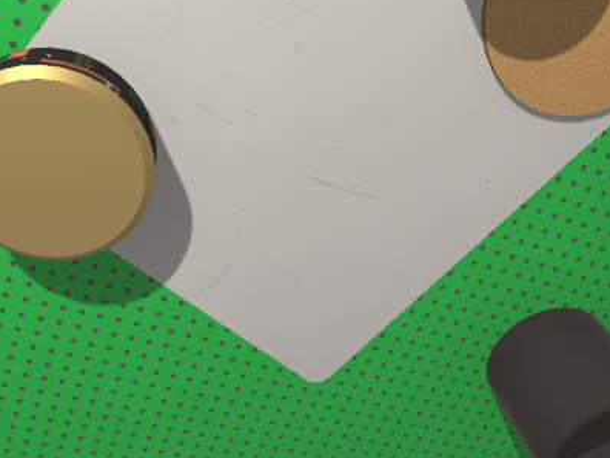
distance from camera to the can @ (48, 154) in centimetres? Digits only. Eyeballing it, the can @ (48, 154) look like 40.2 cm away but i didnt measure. 28
